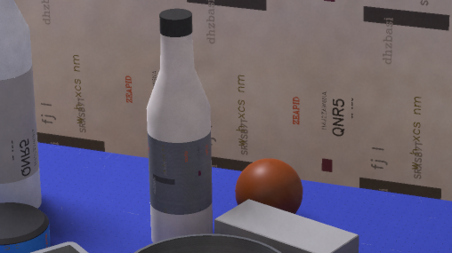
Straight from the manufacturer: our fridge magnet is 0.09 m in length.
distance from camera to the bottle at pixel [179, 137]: 1.6 m
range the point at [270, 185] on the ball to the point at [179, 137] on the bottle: 0.11 m
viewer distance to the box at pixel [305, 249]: 1.52 m
